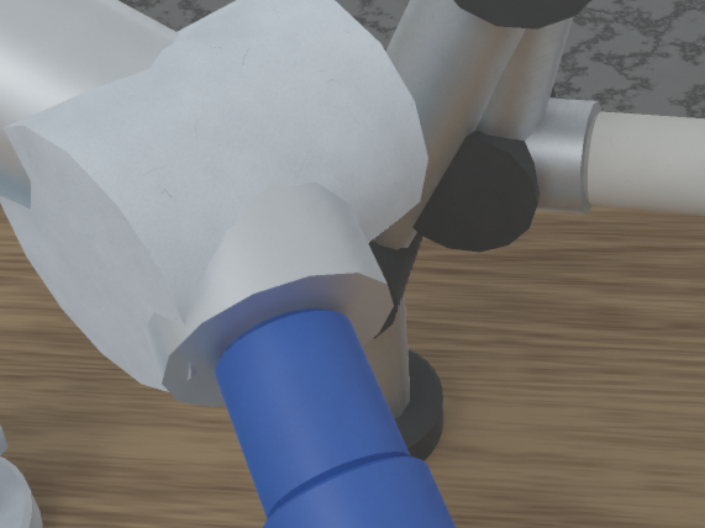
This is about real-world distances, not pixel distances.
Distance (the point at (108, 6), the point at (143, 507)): 49.3 cm
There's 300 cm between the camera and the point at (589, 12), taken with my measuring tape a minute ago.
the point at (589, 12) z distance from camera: 300 cm
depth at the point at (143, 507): 76.6 cm
